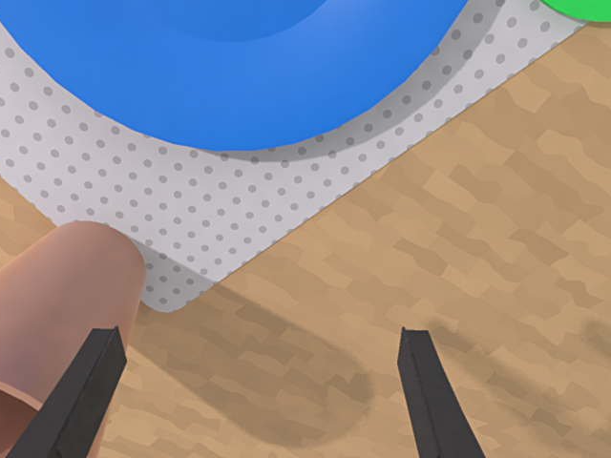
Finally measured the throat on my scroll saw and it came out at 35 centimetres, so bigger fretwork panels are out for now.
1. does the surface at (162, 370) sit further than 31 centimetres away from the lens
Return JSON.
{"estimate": false}
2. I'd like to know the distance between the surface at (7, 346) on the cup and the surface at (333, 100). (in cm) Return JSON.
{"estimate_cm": 14.1}
